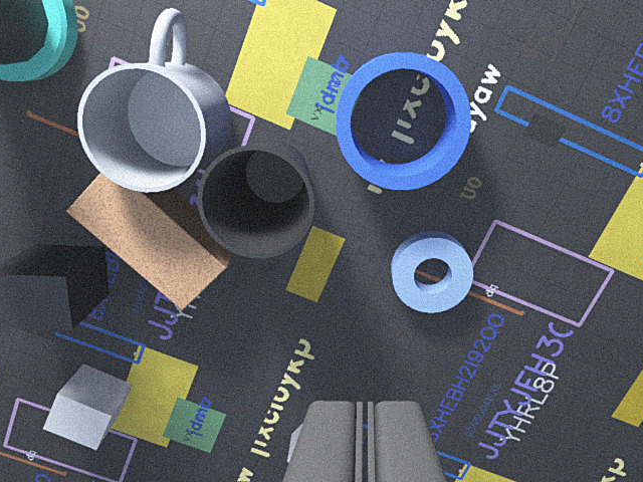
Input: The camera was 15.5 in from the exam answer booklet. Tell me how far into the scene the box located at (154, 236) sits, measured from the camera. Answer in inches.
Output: around 17.1 in
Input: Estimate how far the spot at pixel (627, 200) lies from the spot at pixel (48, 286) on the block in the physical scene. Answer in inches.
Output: around 18.2 in
